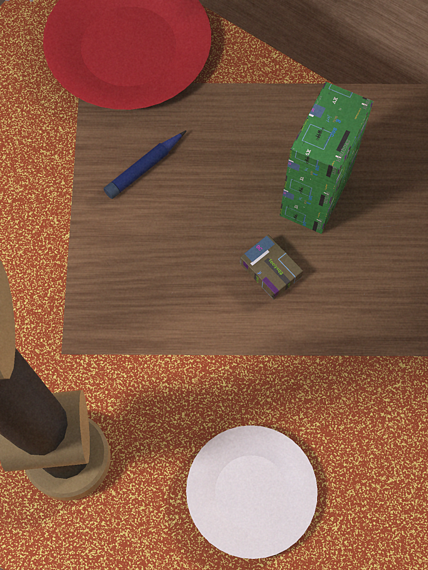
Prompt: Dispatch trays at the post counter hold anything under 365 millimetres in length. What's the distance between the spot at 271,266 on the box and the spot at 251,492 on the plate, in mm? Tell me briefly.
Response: 275 millimetres

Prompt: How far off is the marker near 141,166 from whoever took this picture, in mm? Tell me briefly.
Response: The depth is 1162 millimetres.

